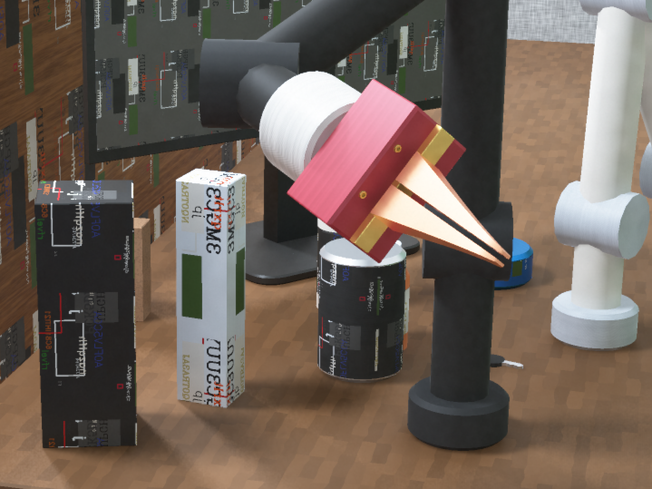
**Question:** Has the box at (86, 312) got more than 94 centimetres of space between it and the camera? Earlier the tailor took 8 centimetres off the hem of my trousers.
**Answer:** yes

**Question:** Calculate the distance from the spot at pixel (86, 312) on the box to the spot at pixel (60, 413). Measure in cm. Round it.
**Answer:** ~8 centimetres

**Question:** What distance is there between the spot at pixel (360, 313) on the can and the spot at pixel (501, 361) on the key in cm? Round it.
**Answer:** ~15 centimetres

